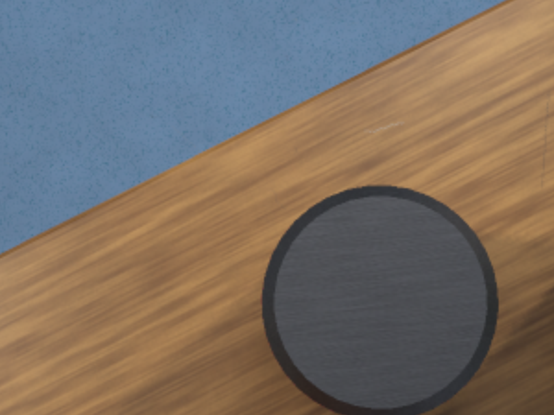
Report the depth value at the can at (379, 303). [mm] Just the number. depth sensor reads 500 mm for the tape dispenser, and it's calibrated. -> 477
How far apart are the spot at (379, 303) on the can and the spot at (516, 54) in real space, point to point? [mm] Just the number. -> 161
